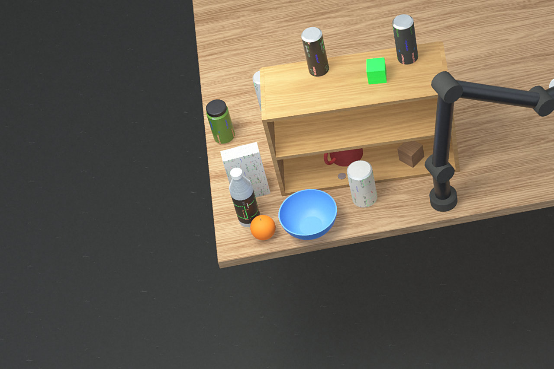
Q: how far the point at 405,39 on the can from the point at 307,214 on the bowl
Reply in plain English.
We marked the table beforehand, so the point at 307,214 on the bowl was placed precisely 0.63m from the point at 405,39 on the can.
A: Taking depth into account, the point at 405,39 on the can and the point at 307,214 on the bowl are 0.63m apart.
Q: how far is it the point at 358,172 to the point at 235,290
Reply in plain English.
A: Measured in 3D, the distance from the point at 358,172 to the point at 235,290 is 1.3m.
